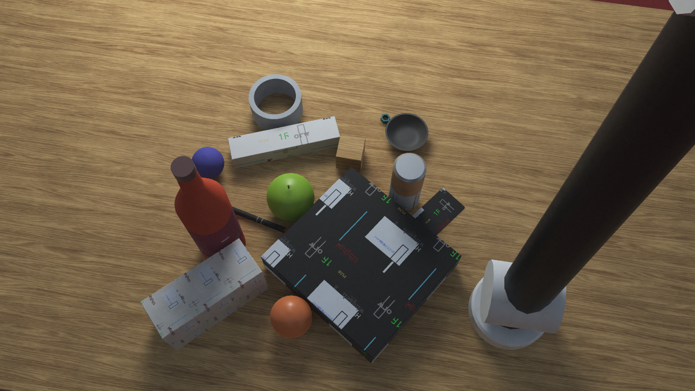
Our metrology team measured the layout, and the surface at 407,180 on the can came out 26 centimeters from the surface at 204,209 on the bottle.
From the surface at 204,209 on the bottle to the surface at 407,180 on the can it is 26 centimeters.
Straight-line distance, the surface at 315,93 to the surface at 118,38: 34.2 centimeters.
